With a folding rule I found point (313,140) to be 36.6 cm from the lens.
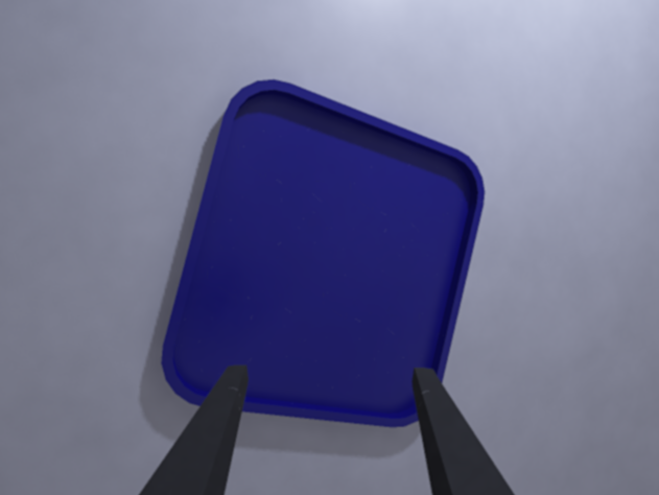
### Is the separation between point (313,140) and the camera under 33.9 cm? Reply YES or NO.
NO

